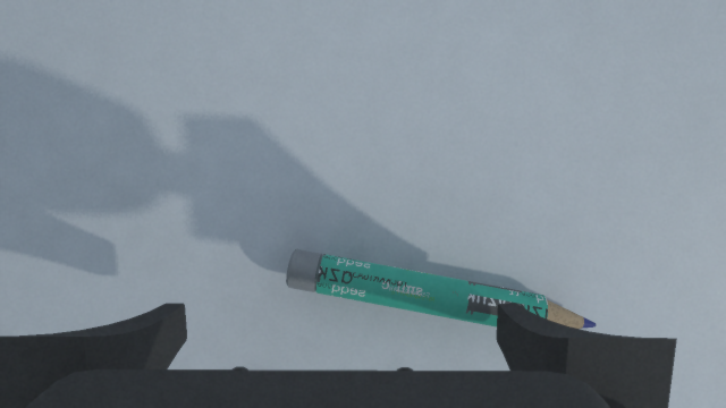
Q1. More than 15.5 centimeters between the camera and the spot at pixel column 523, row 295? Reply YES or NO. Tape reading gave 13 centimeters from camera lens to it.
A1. NO

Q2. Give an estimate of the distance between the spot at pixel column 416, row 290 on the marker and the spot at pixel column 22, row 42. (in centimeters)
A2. 12.8

